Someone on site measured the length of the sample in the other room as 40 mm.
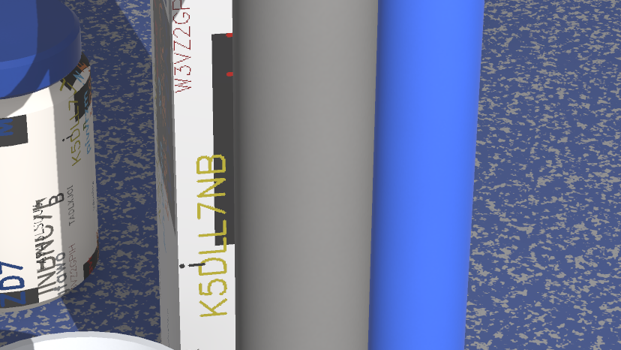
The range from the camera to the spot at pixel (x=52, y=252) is 743 mm.
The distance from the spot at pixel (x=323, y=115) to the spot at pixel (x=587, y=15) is 710 mm.
